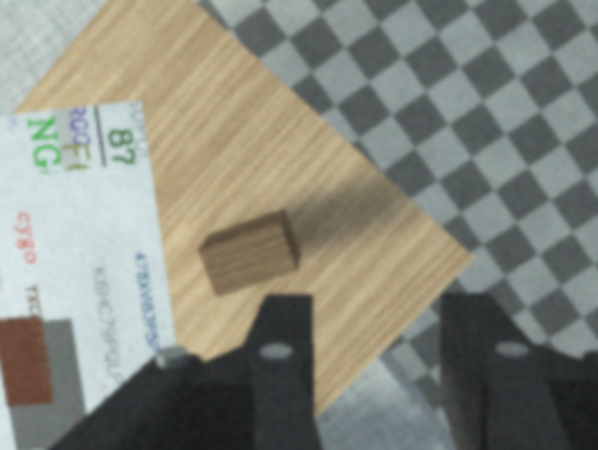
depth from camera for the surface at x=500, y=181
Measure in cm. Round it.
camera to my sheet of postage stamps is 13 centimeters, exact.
114

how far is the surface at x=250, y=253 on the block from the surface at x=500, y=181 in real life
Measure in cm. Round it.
85

